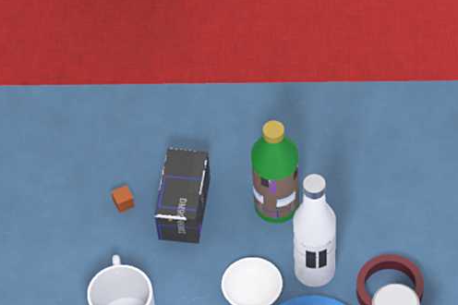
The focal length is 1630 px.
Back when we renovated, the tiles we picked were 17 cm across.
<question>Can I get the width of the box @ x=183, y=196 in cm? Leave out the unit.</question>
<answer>7</answer>
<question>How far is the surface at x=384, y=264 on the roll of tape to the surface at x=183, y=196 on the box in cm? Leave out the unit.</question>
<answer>31</answer>
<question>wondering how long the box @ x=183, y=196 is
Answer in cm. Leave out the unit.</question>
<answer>14</answer>
